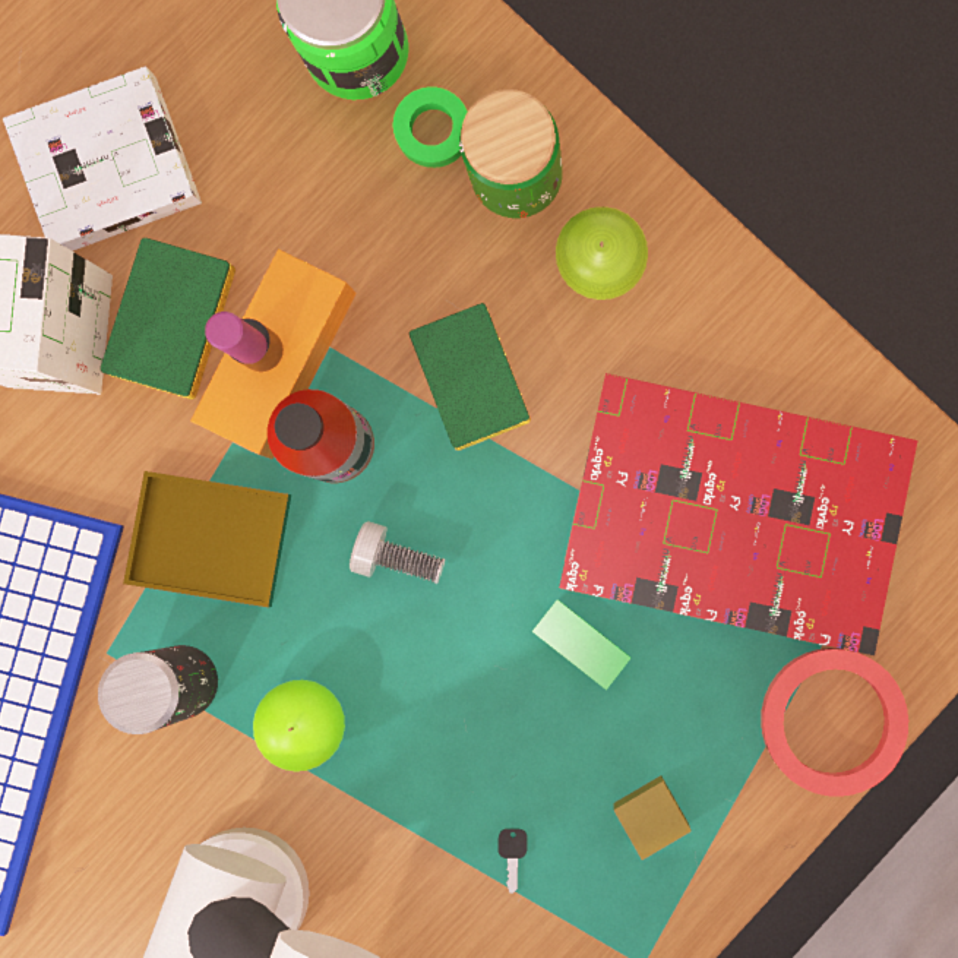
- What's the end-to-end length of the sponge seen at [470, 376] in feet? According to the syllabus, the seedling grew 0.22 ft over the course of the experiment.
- 0.3 ft
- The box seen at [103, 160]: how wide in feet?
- 0.4 ft
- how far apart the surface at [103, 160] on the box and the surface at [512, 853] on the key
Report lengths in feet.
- 1.9 ft
